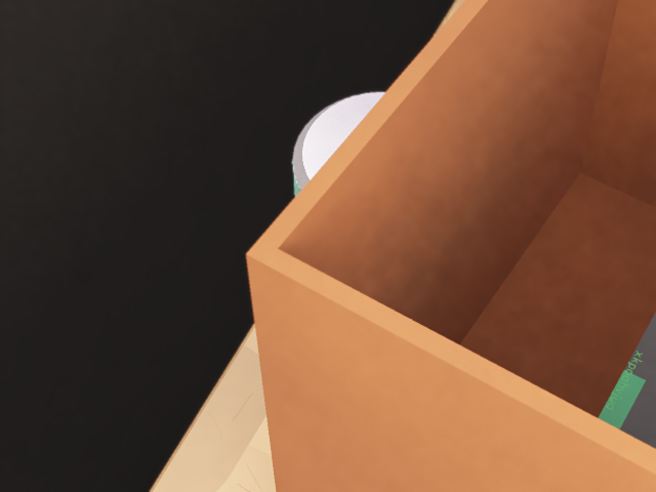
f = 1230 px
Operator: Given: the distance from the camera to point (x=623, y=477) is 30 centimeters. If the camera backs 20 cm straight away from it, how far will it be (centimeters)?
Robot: 50
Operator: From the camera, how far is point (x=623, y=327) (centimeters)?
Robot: 57.4
